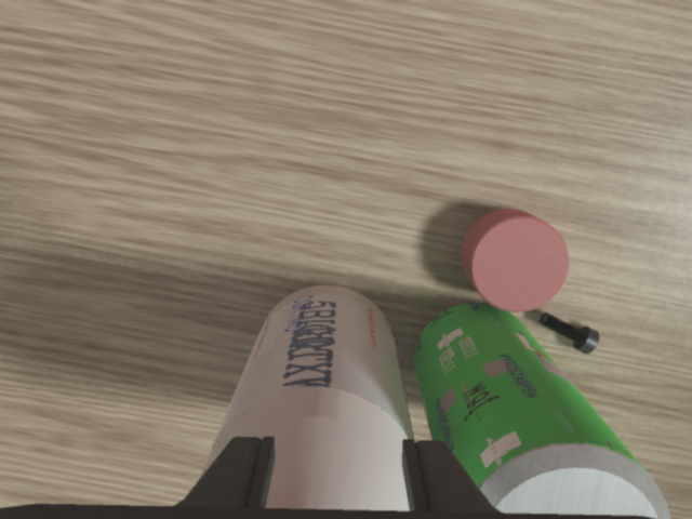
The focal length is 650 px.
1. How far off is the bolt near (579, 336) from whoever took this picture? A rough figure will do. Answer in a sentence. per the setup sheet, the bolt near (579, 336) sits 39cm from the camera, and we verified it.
That's 39cm.
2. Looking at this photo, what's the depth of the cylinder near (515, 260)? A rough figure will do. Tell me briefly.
Depth: 36cm.
